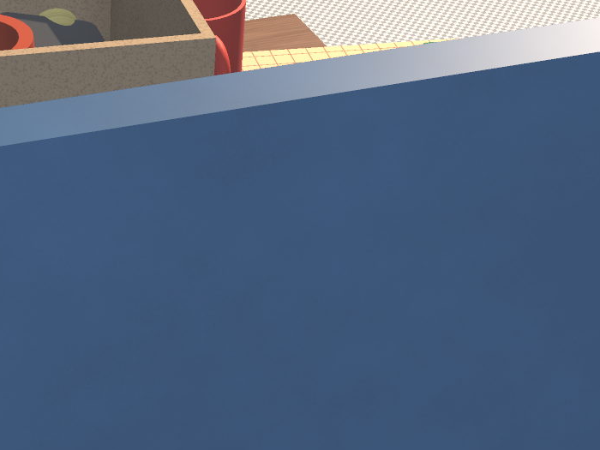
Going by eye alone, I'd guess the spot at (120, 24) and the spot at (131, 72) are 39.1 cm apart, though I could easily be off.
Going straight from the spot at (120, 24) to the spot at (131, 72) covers 23.8 cm.
